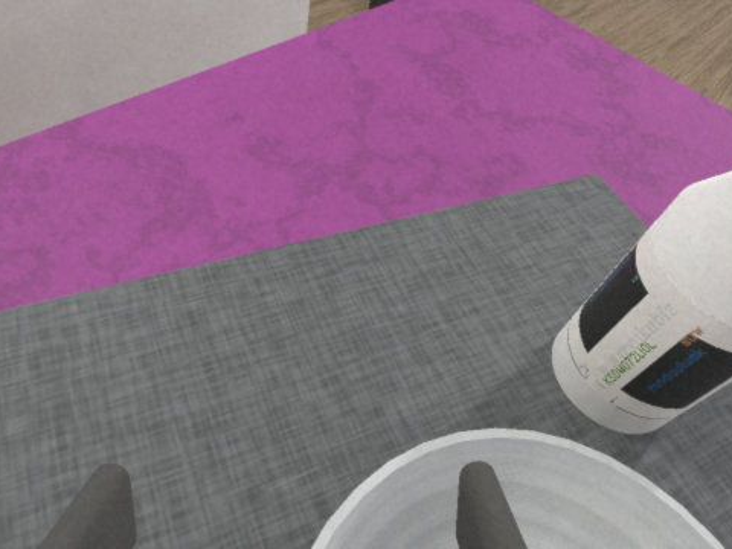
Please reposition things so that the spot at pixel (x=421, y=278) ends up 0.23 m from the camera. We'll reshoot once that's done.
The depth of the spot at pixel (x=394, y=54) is 0.368 m.
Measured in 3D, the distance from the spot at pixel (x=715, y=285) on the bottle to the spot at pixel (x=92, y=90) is 0.53 m.
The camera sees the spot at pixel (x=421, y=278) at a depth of 0.252 m.
